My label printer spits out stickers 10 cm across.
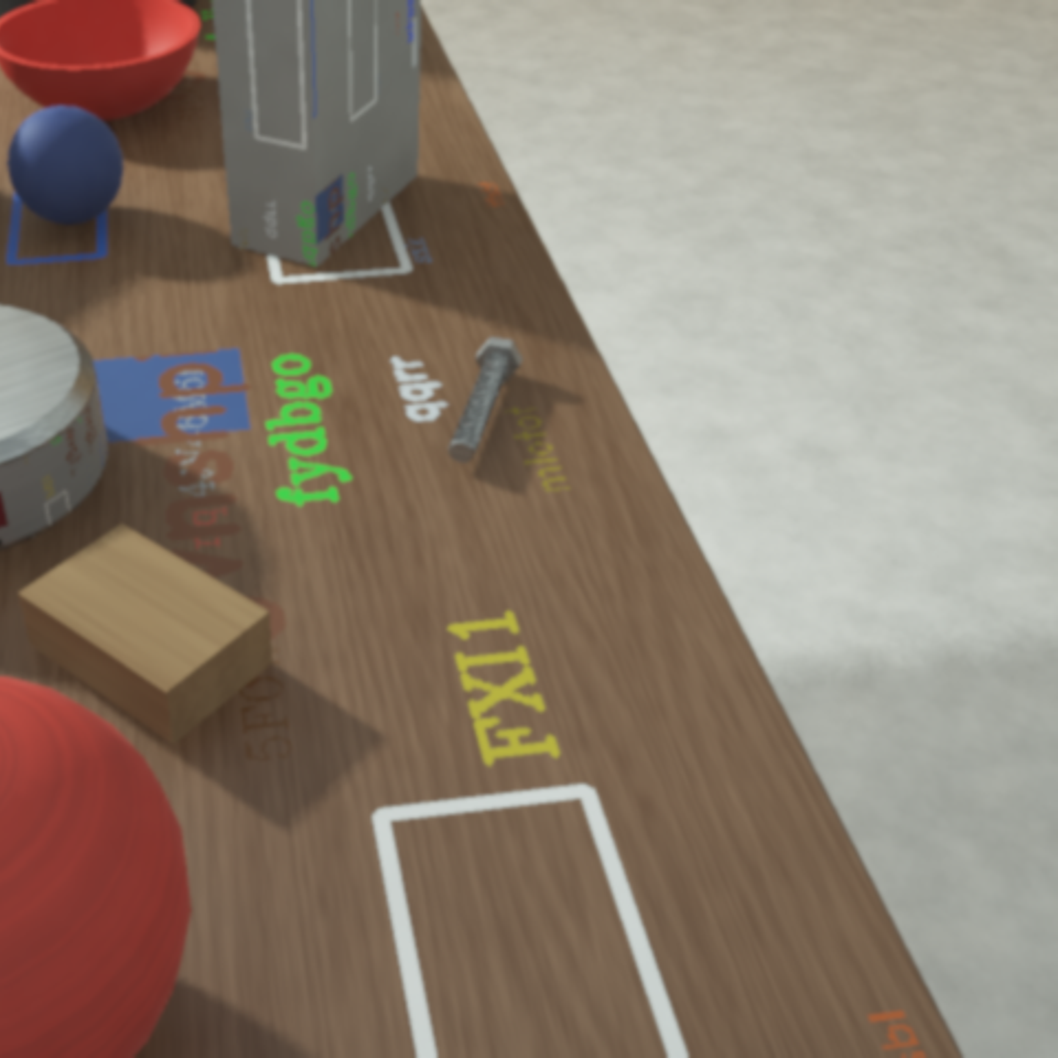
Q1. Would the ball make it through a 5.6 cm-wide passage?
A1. yes

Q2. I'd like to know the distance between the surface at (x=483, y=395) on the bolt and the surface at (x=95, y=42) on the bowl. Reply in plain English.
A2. A straight line from the surface at (x=483, y=395) on the bolt to the surface at (x=95, y=42) on the bowl would be 32.4 cm long.

